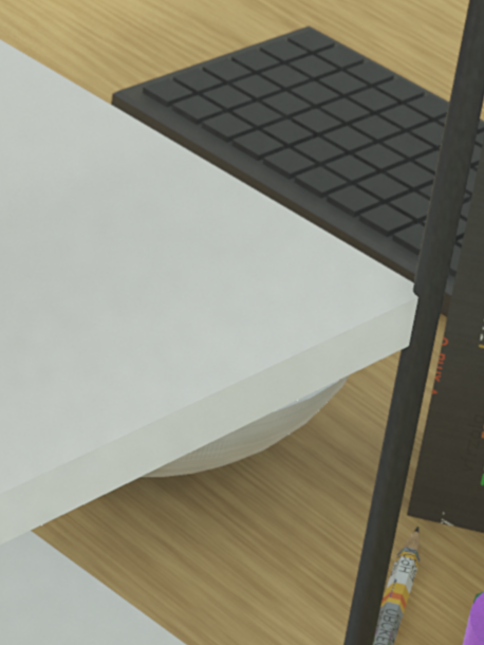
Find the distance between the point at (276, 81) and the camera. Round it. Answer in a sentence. It's about 47 inches away.
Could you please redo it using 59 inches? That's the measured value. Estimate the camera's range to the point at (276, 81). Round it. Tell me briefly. 59 inches from the camera.
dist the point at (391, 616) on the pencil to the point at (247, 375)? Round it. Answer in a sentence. It comes to 12 inches.
